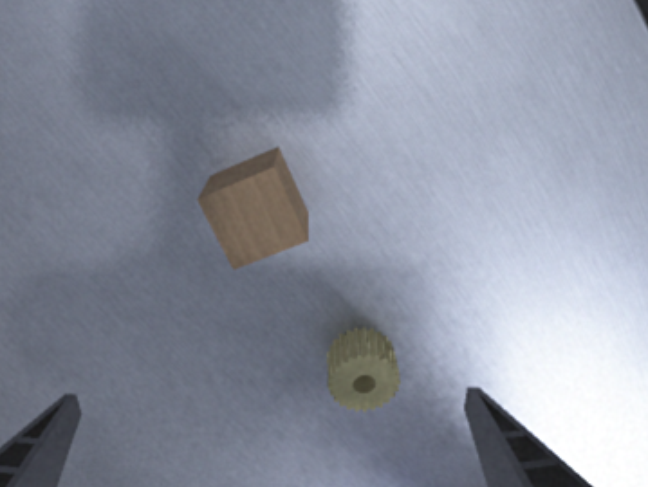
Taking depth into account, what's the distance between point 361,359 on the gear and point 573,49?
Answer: 5.2 in
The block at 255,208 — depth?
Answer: 6.7 in
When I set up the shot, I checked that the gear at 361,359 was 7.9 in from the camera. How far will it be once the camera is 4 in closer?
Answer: 3.9 in
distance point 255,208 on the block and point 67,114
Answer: 3 in
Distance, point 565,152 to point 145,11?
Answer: 6 in
